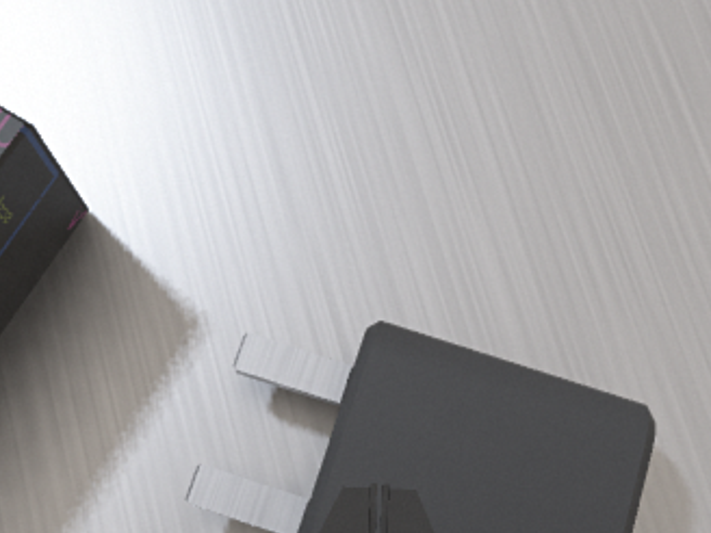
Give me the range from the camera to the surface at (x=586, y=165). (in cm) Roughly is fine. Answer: 20
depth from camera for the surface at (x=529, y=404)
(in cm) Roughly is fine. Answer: 17
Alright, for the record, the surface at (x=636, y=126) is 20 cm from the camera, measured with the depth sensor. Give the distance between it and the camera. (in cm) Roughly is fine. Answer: 20
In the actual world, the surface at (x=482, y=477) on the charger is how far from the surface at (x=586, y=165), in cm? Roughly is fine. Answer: 7
